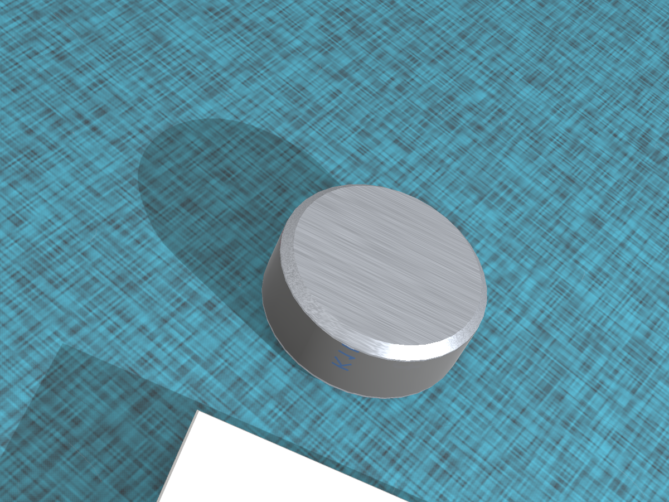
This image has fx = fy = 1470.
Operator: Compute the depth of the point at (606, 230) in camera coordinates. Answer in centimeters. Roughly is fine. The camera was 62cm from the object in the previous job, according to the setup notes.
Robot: 67
